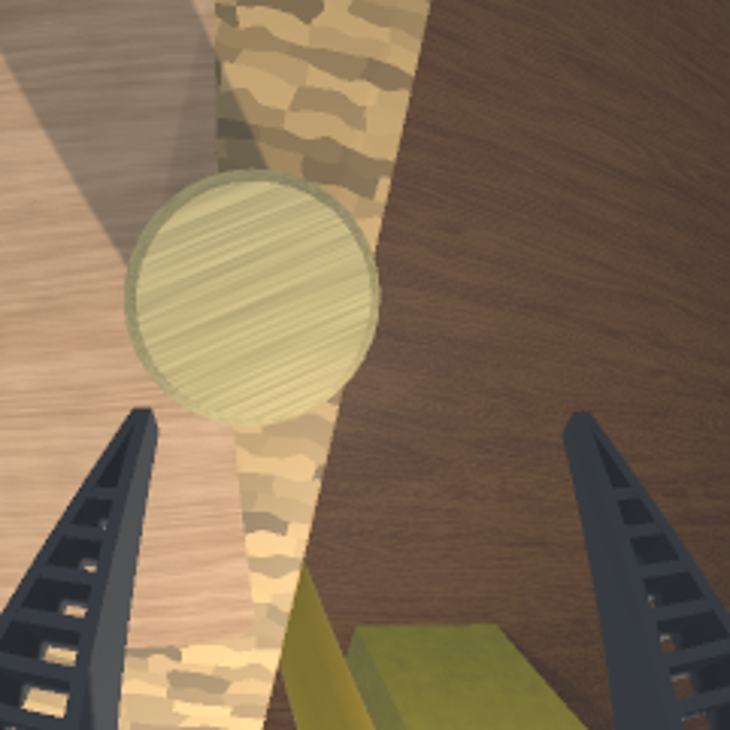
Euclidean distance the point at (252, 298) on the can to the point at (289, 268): 13 millimeters
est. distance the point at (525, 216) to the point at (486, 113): 247 millimeters
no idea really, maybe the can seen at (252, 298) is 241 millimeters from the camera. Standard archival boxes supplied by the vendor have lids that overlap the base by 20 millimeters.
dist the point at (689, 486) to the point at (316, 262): 1816 millimeters
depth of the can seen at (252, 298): 160 millimeters
